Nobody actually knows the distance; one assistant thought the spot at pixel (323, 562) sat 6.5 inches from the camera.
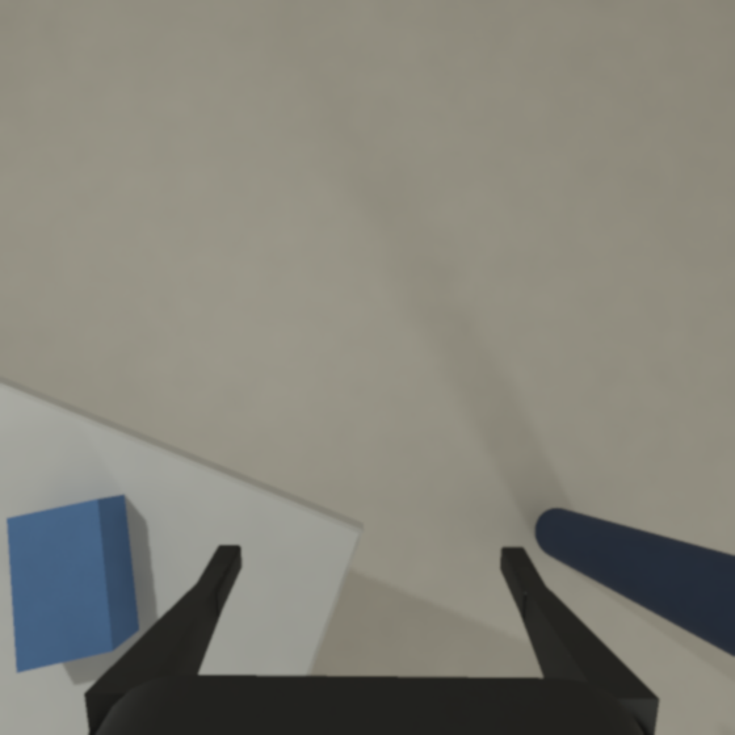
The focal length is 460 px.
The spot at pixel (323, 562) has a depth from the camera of 9.2 inches.
